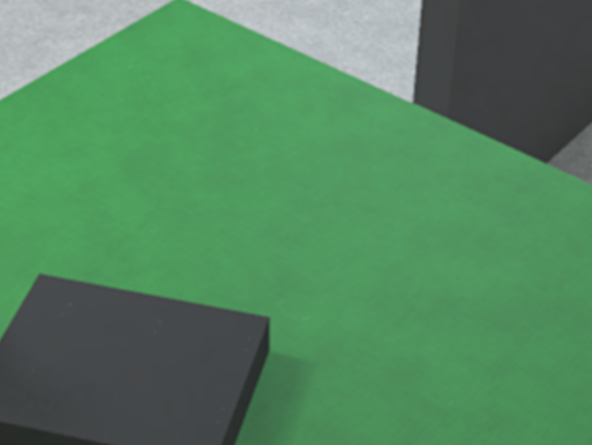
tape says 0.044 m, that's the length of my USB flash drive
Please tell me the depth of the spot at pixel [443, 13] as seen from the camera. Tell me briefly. About 2.08 m from the camera.
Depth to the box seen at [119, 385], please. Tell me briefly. Estimated at 1.21 m.
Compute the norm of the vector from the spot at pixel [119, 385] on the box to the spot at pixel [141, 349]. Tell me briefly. Somewhere around 0.05 m.
